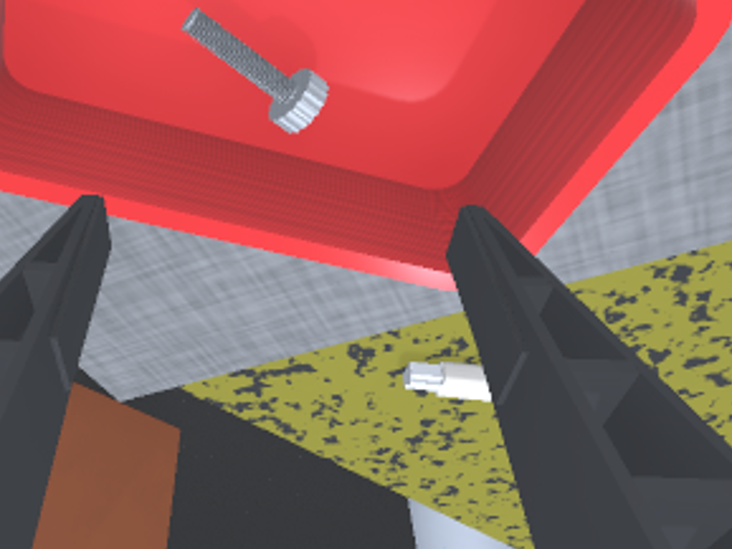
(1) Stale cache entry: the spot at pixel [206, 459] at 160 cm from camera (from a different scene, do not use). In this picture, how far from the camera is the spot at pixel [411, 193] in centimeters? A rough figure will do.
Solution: Close to 21 cm.
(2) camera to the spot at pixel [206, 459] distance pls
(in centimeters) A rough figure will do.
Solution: The depth is 170 cm.
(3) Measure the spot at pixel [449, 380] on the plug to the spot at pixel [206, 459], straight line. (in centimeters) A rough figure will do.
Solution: Approximately 156 cm.
